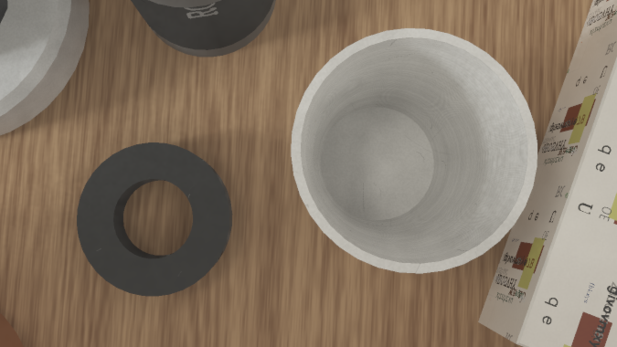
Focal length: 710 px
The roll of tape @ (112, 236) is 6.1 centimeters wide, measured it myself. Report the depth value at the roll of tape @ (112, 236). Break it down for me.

Actual size = 6.1 cm (your figure)
Edge pixels: (97, 169), (210, 269)
Size in the image = √((210 - 97)² + (269 - 169)²) = 151 px
Depth = focal length · actual size / size in the image = 710 · 6.1 / 151 = 28.7 cm
